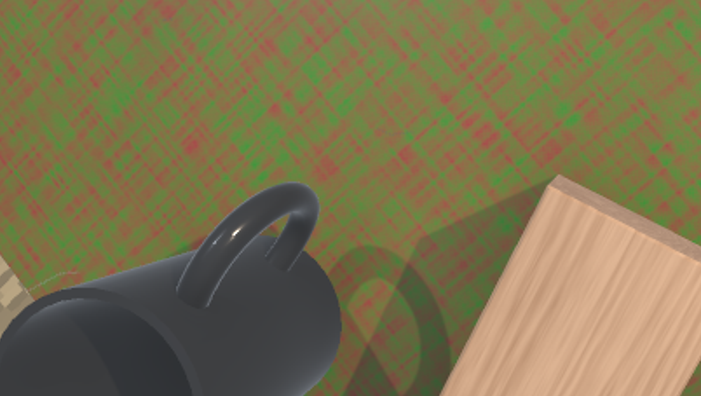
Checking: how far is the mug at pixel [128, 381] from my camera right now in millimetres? 267
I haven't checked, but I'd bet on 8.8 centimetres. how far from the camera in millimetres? 267
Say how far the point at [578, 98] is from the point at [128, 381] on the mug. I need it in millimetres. 187
